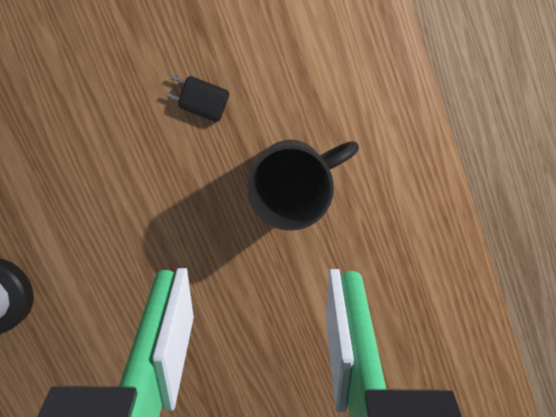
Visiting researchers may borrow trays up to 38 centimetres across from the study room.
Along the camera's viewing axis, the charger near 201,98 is 49 centimetres out.
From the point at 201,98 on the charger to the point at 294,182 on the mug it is 14 centimetres.
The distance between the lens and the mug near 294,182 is 52 centimetres.
